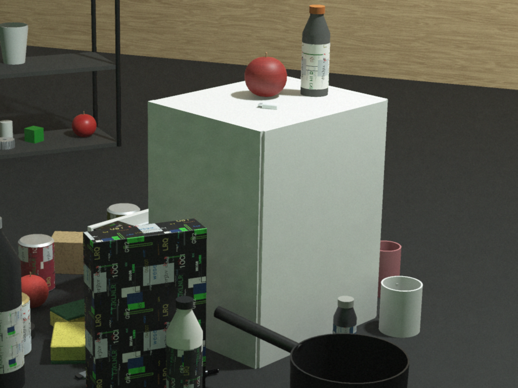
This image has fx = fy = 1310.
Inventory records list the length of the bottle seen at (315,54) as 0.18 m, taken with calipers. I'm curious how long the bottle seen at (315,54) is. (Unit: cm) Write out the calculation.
True size: about 18.0 cm (from the question)
Answer: 18.0 cm
